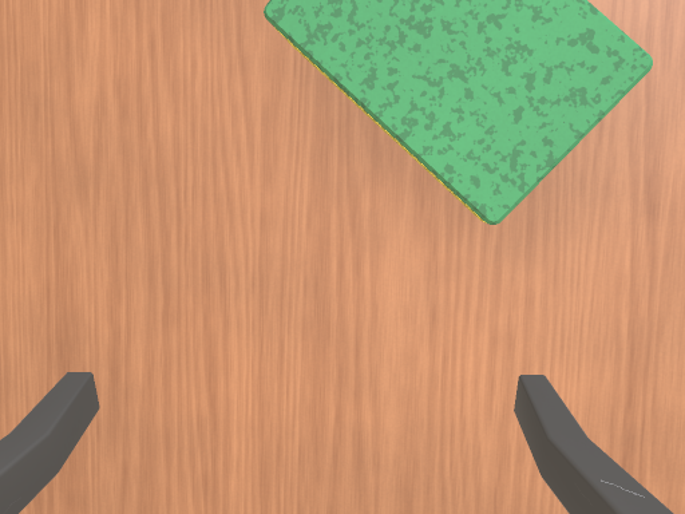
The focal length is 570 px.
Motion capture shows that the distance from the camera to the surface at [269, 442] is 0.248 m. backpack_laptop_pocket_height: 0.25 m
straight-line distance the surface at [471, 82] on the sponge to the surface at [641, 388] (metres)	0.134
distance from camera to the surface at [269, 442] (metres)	0.248
